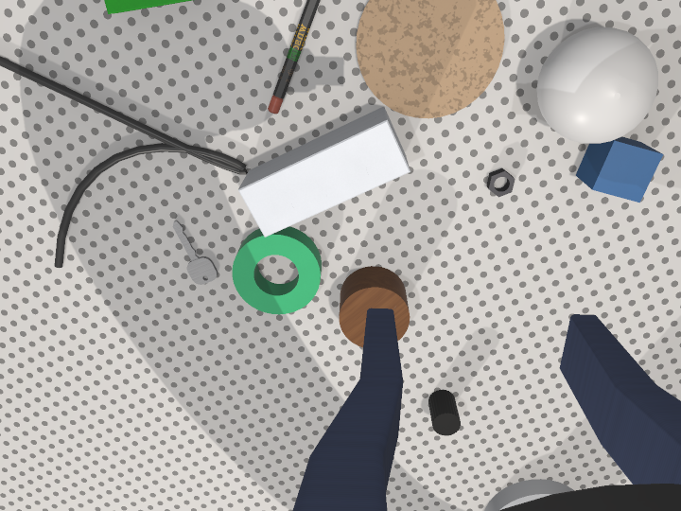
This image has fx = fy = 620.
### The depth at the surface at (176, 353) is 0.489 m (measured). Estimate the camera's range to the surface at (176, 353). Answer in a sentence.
The camera sees the surface at (176, 353) at a depth of 0.489 m.

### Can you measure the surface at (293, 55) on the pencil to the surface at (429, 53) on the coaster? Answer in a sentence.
The vector from the surface at (293, 55) on the pencil to the surface at (429, 53) on the coaster has a length of 0.086 m.

